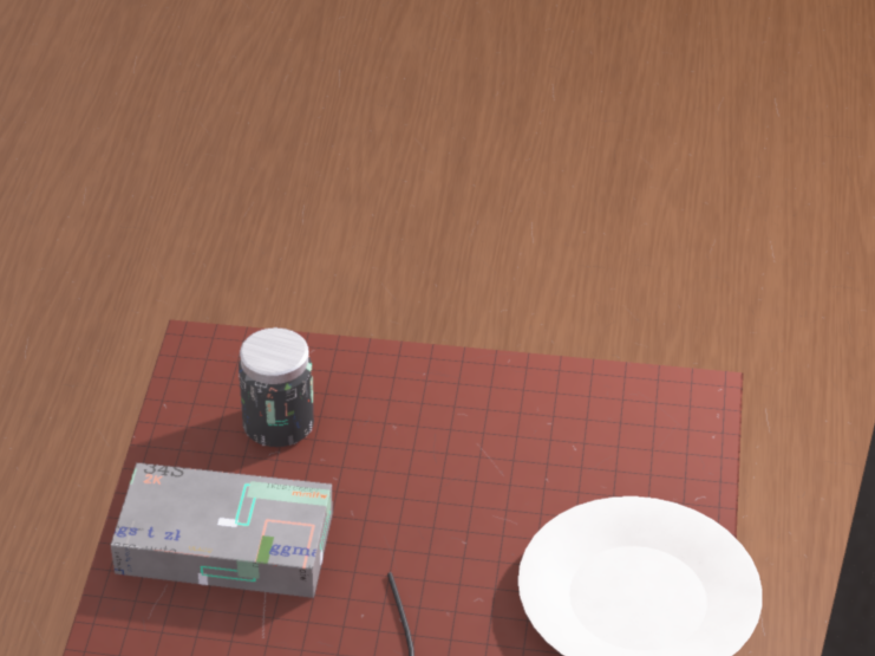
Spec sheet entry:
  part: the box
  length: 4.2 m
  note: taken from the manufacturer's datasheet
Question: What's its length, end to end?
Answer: It looks closer to 0.18 m, so I'd double-check that 4.2 m.

